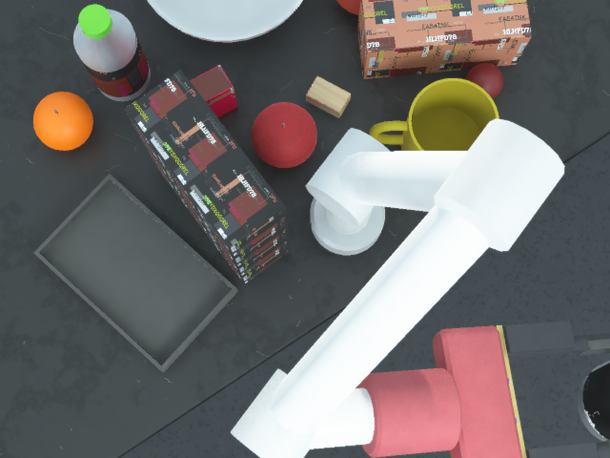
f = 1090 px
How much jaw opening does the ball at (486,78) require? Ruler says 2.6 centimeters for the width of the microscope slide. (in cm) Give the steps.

Depth ~ 114.8 cm
Edges: (473, 67), (501, 88)
Size in the image = sqrt((501 - 473)**2 + (88 - 67)**2) = 35 px
True size = depth * size in the image / focal length = 114.8 * 35 / 1090 = 3.7 cm
